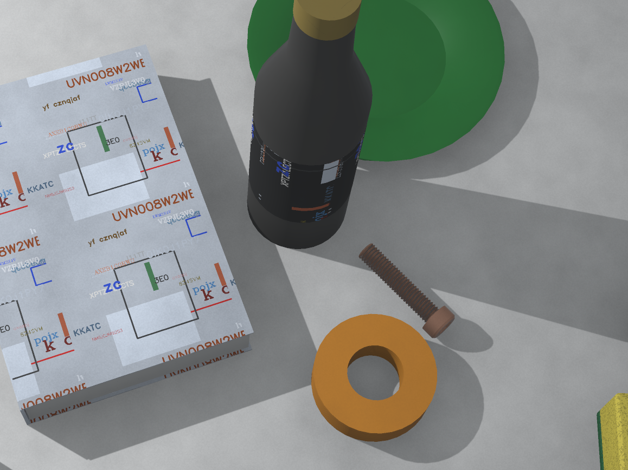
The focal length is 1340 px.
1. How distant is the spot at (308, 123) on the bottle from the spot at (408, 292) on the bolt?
~0.157 m
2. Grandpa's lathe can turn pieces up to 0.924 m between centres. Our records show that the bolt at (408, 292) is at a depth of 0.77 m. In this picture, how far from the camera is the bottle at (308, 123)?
0.653 m.
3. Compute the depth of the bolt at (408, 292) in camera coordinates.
Depth: 0.77 m.
